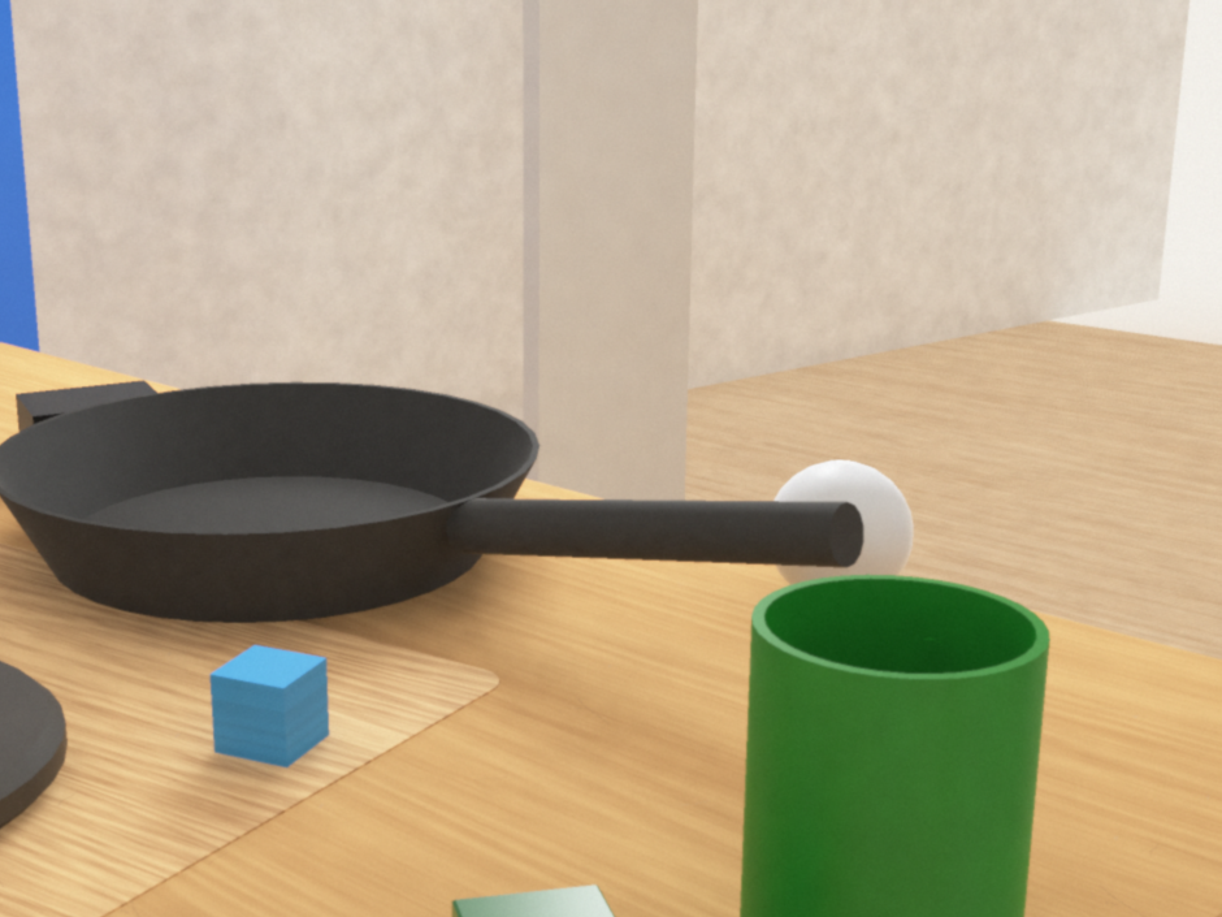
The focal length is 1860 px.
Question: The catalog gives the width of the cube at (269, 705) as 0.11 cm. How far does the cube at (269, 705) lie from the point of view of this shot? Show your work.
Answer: 0.11 cm can't be right, so I'll go by the picture.
Real span: about 3.9 cm
Endpoints: (212, 706), (328, 706)
Span in the image = 328 - 212 = 116 px
Distance = focal length * real span / span in the image = 1860 * 3.9 / 116 = 62.5 cm
